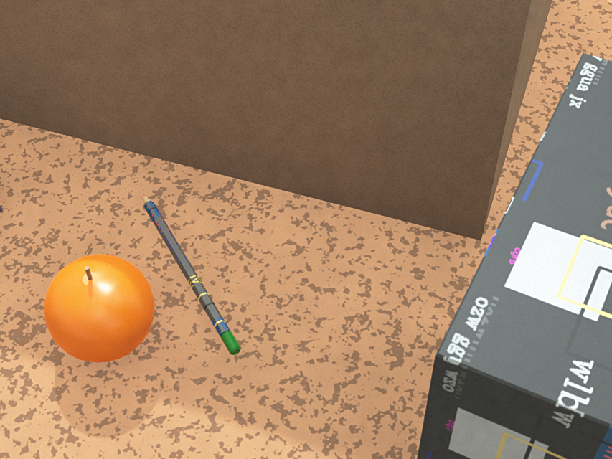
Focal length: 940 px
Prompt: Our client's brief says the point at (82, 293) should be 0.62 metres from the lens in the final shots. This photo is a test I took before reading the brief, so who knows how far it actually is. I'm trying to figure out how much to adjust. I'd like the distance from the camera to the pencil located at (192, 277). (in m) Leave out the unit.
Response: 0.579

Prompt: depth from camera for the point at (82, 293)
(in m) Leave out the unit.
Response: 0.512

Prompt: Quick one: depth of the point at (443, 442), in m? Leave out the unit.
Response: 0.337

